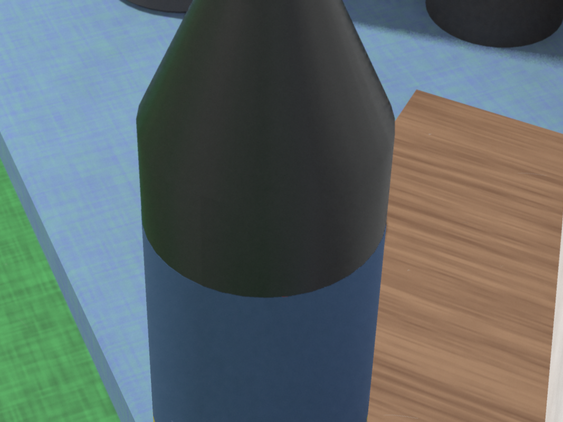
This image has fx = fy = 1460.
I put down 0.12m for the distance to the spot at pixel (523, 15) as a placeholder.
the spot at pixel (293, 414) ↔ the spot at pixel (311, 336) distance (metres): 0.035
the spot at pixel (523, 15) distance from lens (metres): 0.76
